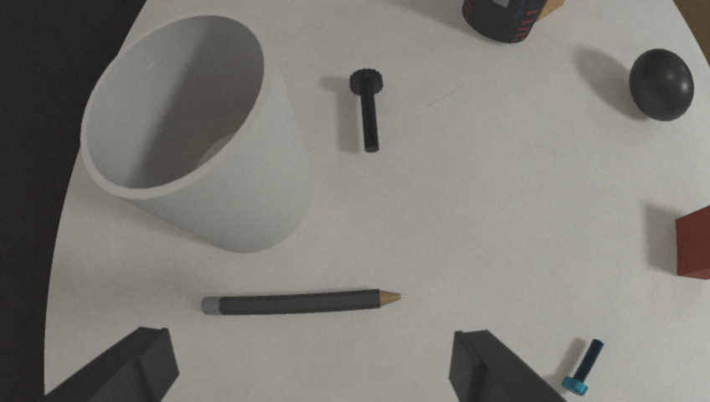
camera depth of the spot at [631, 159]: 183 mm
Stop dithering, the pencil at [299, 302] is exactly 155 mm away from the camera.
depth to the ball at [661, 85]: 155 mm
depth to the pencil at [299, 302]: 155 mm
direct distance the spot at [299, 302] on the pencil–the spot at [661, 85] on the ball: 260 mm
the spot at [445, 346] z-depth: 155 mm
